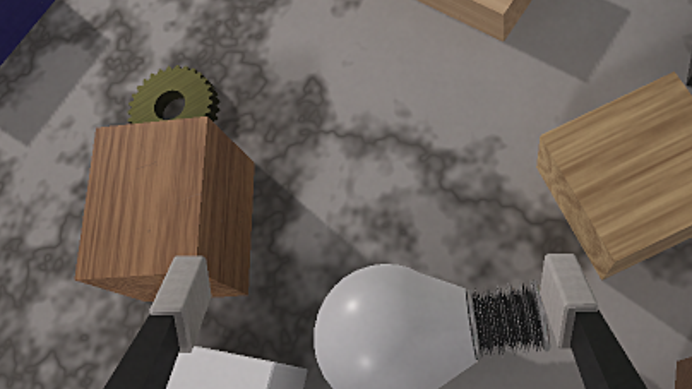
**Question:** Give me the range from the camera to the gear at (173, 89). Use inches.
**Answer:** around 12.5 inches

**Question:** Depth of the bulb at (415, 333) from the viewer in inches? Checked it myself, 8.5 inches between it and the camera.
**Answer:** 8.5 inches

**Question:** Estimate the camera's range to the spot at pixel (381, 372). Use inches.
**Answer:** around 8.5 inches

